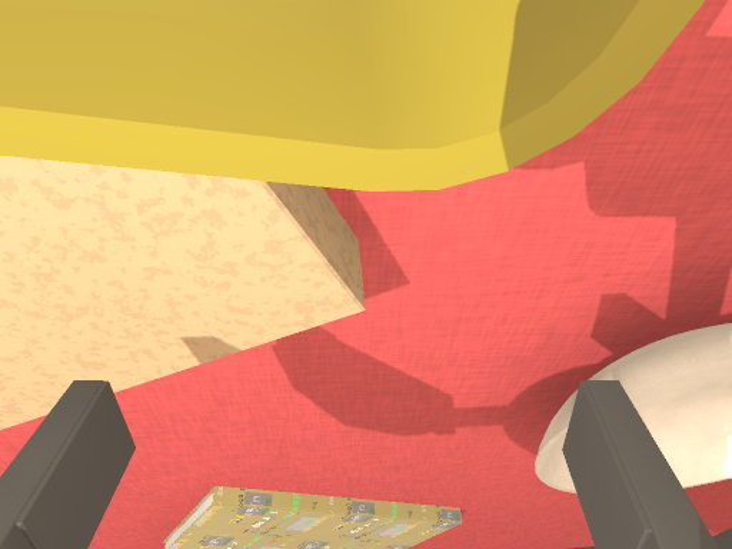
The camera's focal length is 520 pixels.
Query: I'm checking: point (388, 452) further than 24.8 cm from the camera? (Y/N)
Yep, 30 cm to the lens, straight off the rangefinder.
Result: Y.
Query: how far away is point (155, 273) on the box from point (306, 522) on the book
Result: 28.5 cm.
